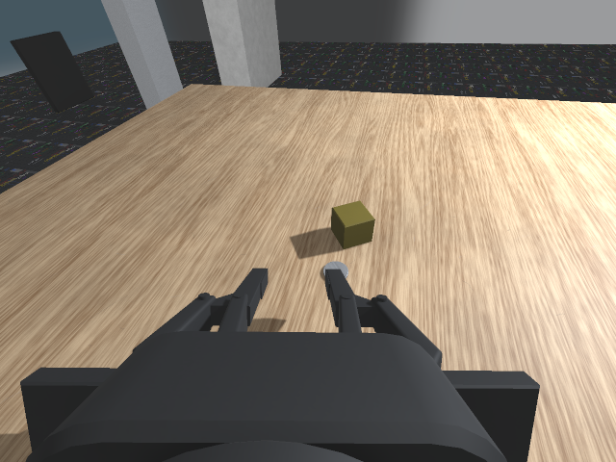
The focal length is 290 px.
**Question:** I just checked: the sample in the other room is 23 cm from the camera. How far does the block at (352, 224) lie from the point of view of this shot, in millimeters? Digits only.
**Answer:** 210

